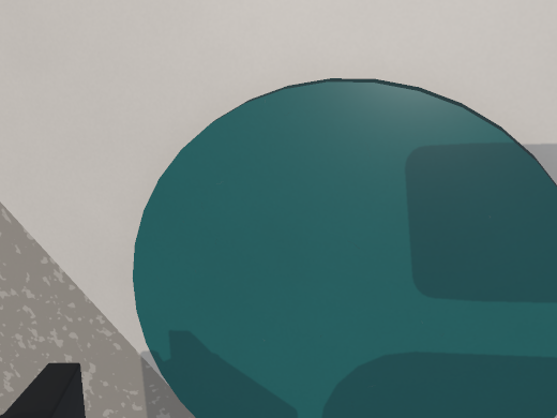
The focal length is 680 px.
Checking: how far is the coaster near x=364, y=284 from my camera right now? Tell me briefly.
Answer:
The range from the camera to the coaster near x=364, y=284 is 147 mm.
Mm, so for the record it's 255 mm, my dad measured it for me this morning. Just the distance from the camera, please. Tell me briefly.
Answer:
The distance from the camera to the coaster near x=364, y=284 is 255 mm.
